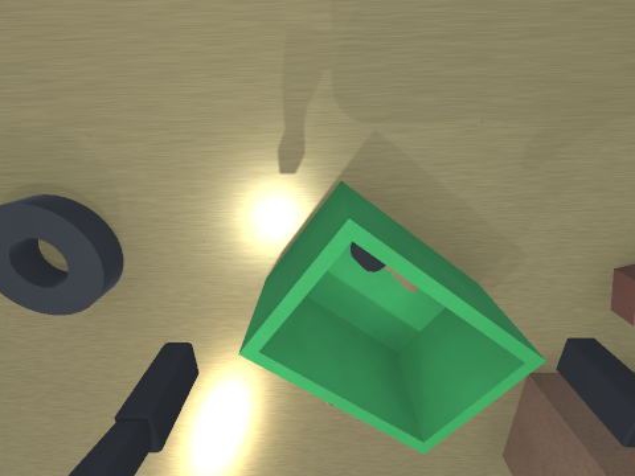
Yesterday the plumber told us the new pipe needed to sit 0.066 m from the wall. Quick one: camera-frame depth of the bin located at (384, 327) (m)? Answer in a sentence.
The camera depth at the bin located at (384, 327) is 0.212 m.
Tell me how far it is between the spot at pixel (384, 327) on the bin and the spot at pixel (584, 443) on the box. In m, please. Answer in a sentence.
The 3D distance between the spot at pixel (384, 327) on the bin and the spot at pixel (584, 443) on the box comes to 0.132 m.
